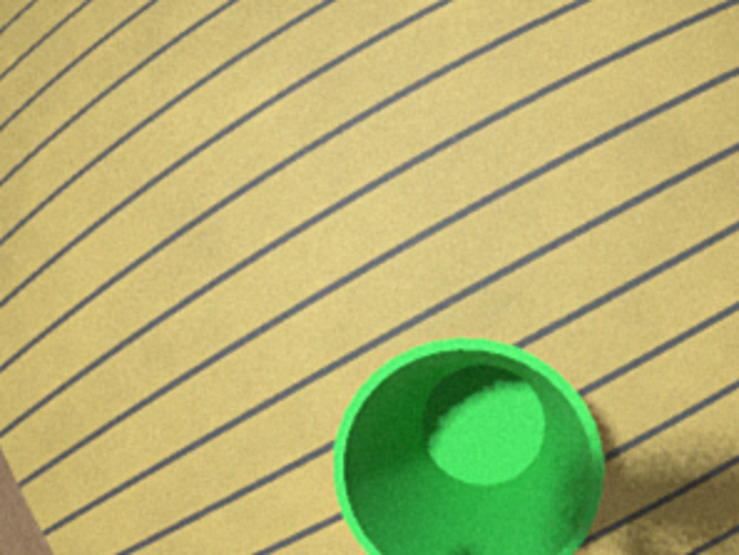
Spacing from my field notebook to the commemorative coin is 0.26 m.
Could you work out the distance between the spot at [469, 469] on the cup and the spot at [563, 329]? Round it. ~0.06 m.
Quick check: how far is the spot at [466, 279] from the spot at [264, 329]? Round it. ~0.08 m.
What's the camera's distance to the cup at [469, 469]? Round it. ~0.24 m.
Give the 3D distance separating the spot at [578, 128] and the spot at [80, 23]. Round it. ~0.24 m.
